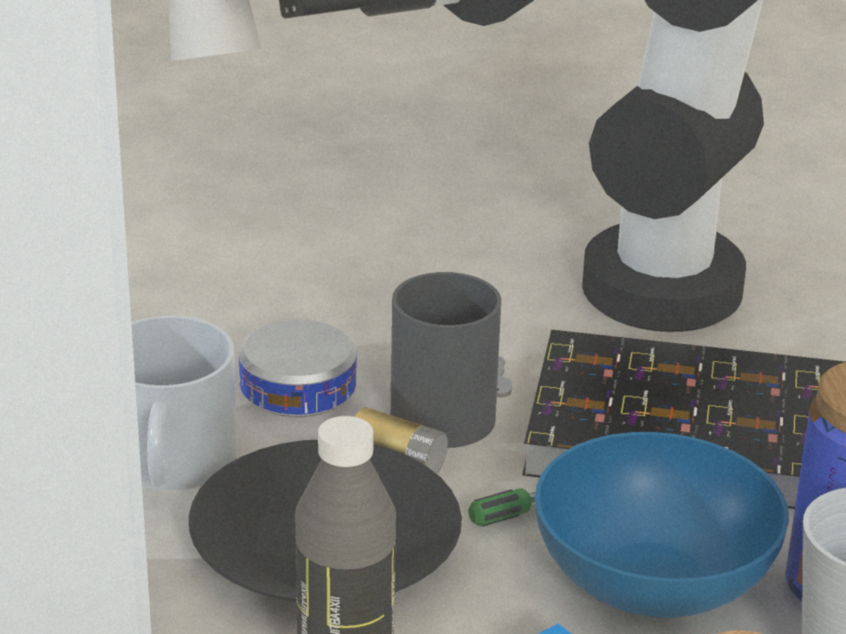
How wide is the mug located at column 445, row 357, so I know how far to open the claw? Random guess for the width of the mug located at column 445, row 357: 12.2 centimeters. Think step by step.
Distance ≈ 138.4 cm
Edges: (391, 358), (497, 360)
Apparent size = sqrt((497 - 391)^2 + (360 - 358)^2) = 106 px
Focal length ≈ 2010 px
Actual size = distance * apparent size / focal length = 138.4 * 106 / 2010 = 7.3 cm
